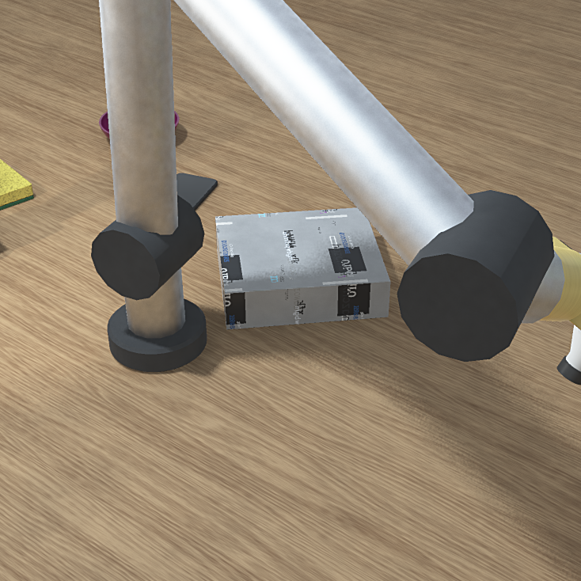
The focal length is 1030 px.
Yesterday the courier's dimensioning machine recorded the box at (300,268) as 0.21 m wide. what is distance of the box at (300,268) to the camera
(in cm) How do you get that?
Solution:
Actual size ≈ 21.0 cm (your figure)
Edge pixels: (220, 273), (383, 260)
Size in pixels = √((383 - 220)² + (273 - 260)²) = 164 px
Depth = focal length × actual size / size in pixels = 1030 × 21.0 / 164 = 131.9 cm
